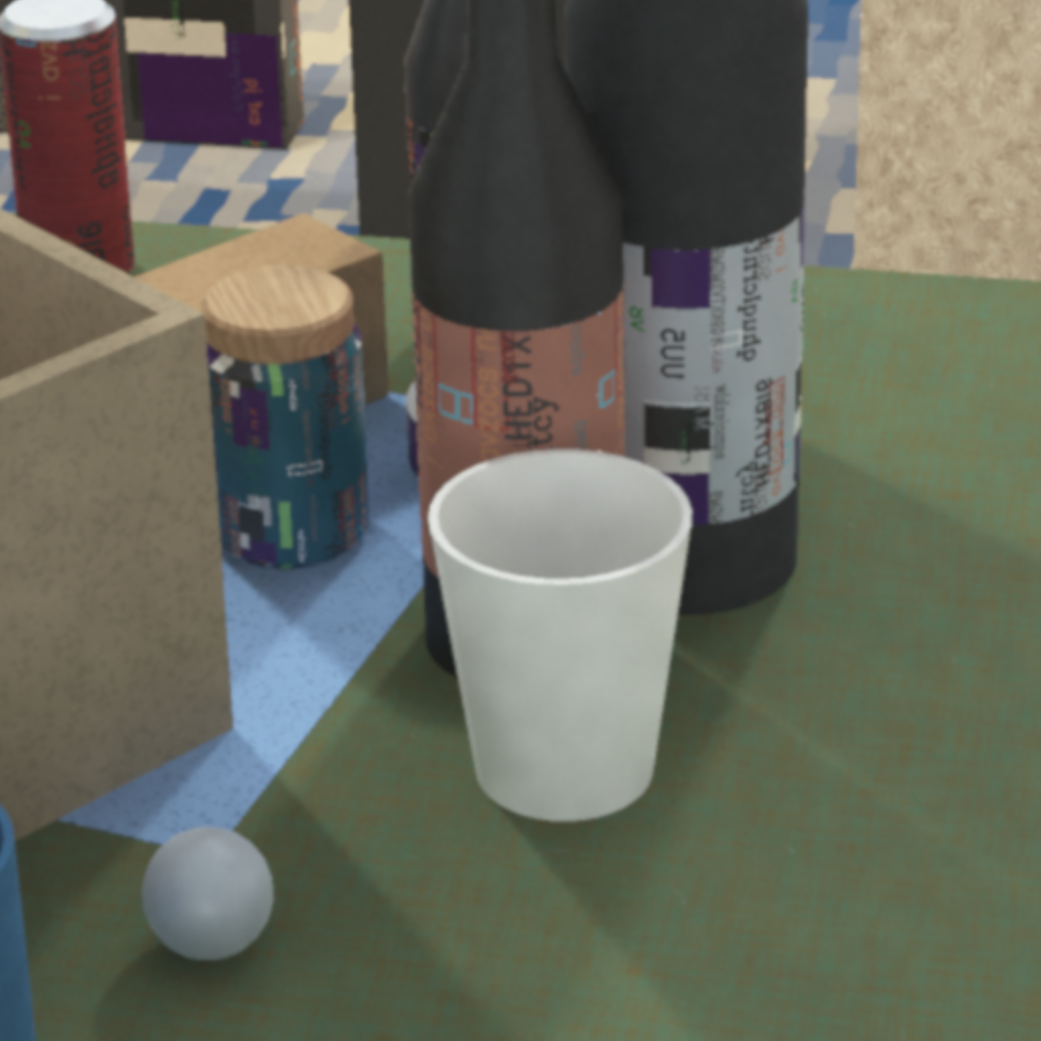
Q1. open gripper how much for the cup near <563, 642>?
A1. 7.6 cm.

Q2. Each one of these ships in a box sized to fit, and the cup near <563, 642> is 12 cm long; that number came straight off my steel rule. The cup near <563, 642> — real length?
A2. 12 cm.

